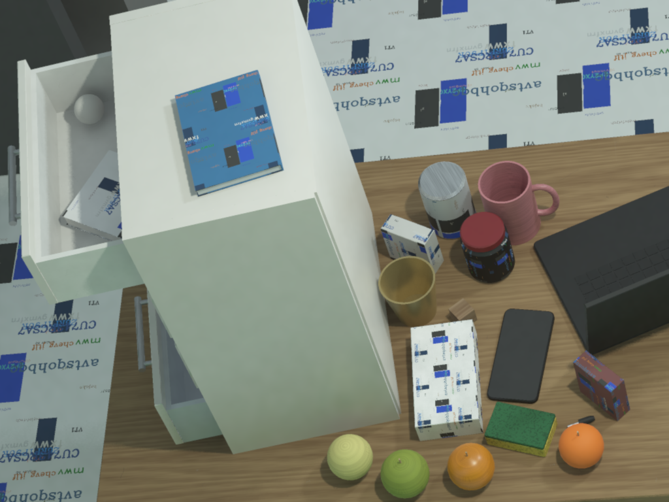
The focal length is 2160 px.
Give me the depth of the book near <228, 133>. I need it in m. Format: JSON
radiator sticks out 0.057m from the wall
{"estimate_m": 2.82}
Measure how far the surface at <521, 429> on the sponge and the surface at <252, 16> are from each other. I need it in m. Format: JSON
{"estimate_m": 0.71}
